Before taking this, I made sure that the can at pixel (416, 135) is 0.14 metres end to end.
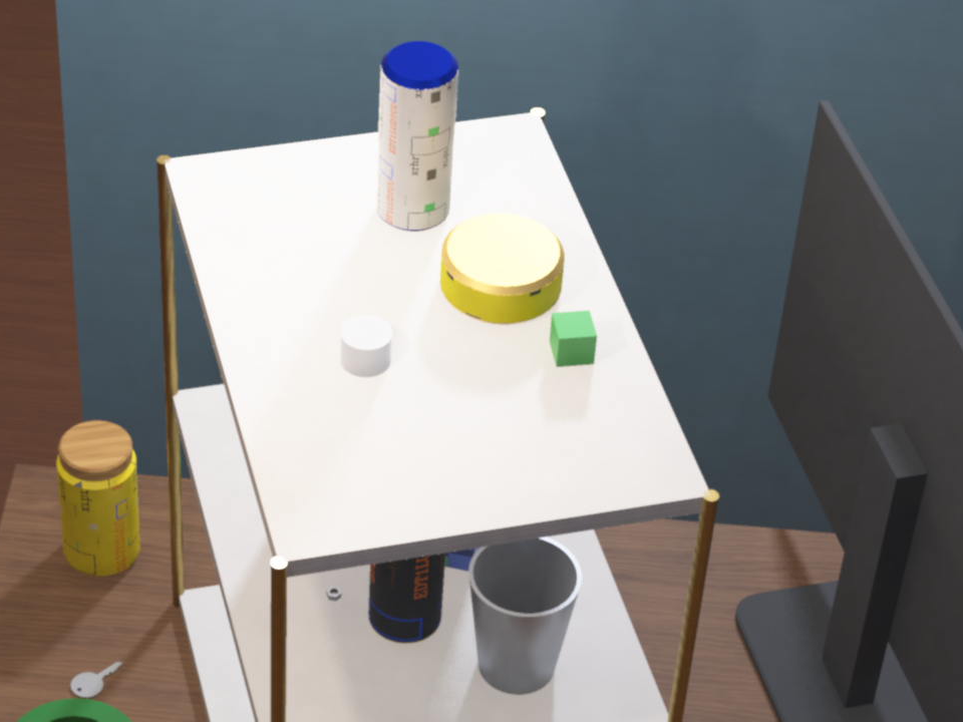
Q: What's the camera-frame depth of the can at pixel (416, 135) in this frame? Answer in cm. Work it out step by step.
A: True size ≈ 14.0 cm (your figure)
Edge pixels: (413, 231), (420, 41)
Size in pixels = √((420 - 413)² + (231 - 41)²) = 190 px
Focal length ≈ 2720 px
Distance = focal length · true size / size in pixels = 2720 · 14.0 / 190 = 200.4 cm
